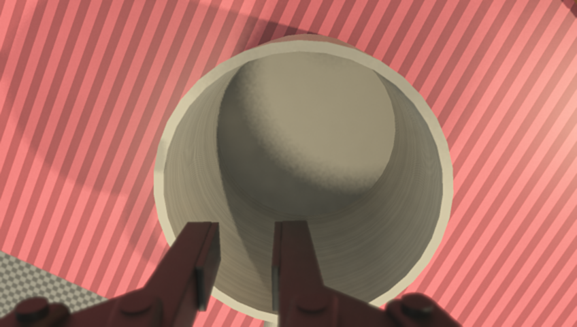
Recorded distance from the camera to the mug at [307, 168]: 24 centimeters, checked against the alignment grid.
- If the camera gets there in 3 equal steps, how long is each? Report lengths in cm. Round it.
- 8 centimeters.
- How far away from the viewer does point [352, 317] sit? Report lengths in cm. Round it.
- Around 7 centimeters.
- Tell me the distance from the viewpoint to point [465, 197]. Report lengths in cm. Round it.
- Around 24 centimeters.
